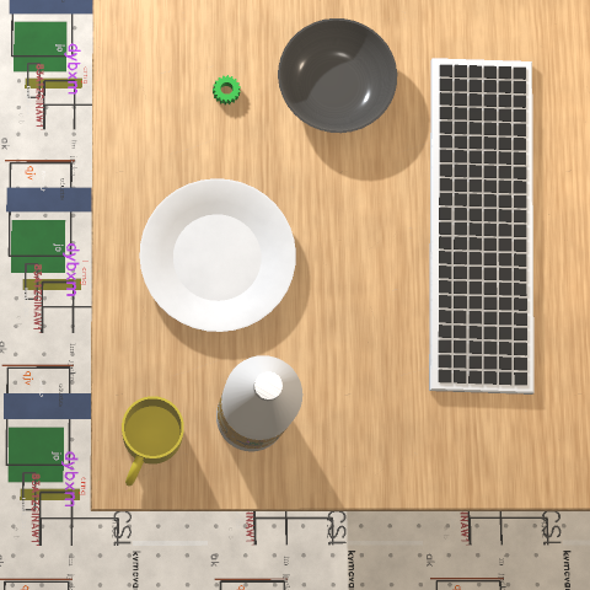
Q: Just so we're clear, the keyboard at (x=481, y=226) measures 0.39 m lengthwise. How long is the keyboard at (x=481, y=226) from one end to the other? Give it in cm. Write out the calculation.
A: Actual size ≈ 39.0 cm (given)
No estimate is needed, so the answer is 39.0 cm.
